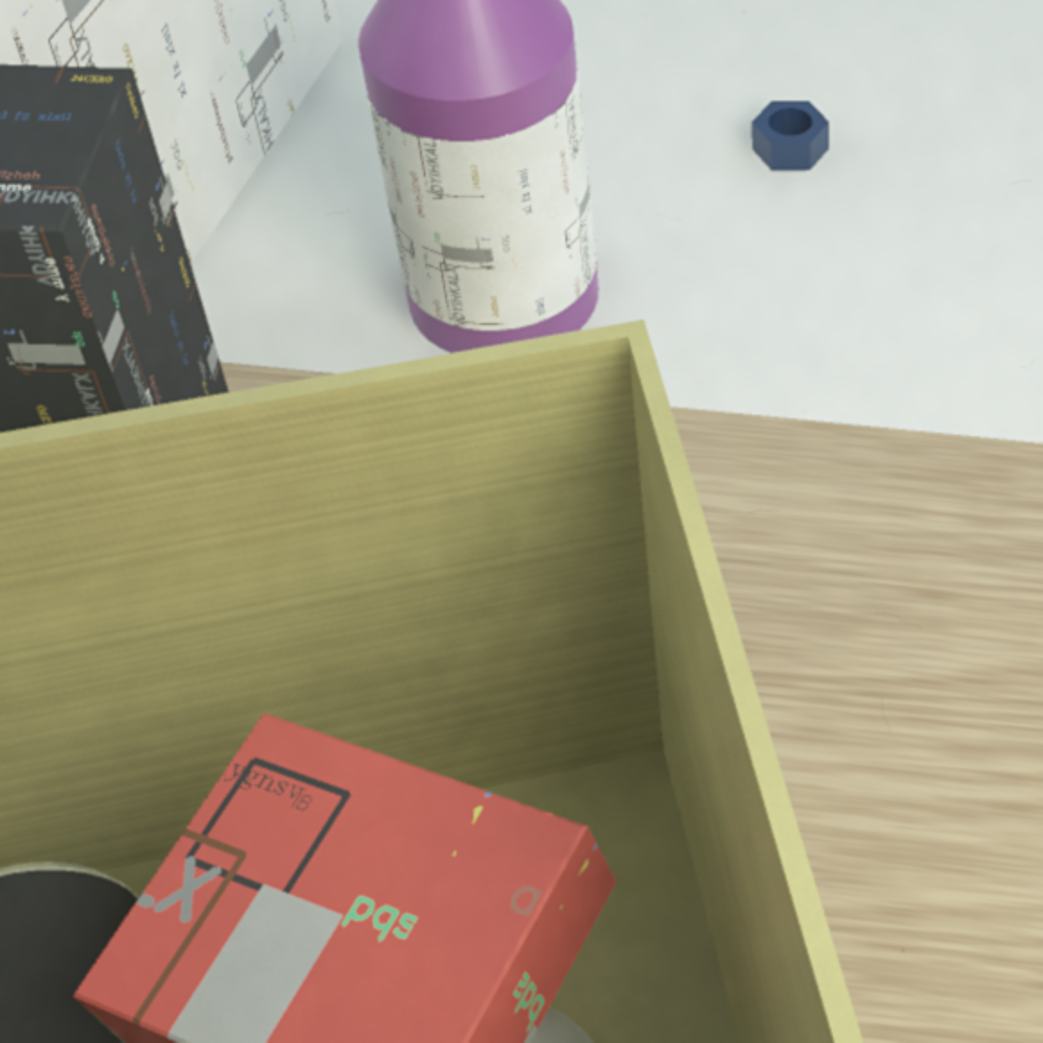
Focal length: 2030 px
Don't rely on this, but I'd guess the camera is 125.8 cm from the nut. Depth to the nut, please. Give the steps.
Physical size: about 2.8 cm
Opposite edges: (753, 135), (828, 135)
Size in pixels = 828 - 753 = 75 px
Distance = focal length * physical size / size in pixels = 2030 * 2.8 / 75 = 75.8 cm
